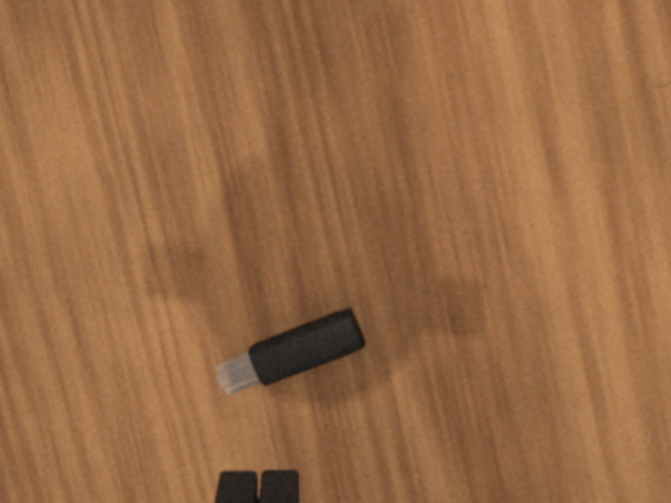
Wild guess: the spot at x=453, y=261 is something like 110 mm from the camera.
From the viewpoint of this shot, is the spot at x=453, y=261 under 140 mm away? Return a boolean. False
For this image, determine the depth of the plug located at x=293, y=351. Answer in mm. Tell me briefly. Approximately 194 mm.
